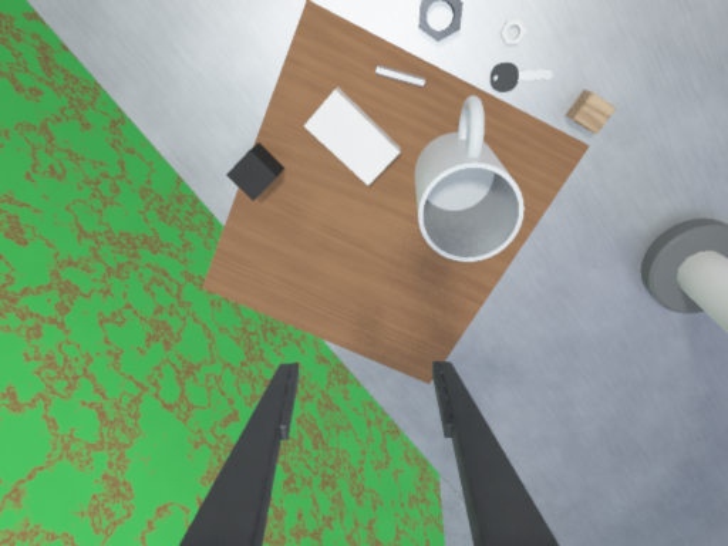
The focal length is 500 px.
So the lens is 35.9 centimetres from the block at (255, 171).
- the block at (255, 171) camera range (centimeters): 35.9
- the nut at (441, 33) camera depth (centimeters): 32.4
